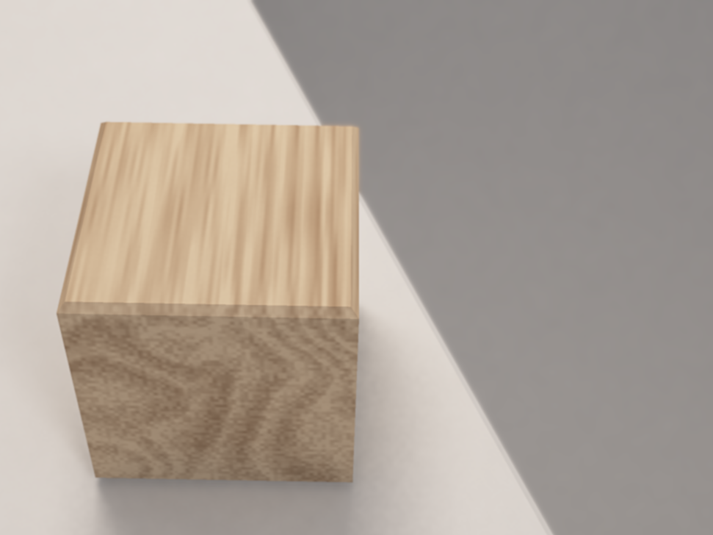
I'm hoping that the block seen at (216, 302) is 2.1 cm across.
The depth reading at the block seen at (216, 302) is 19.2 cm.
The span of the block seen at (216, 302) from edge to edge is 4.8 cm.
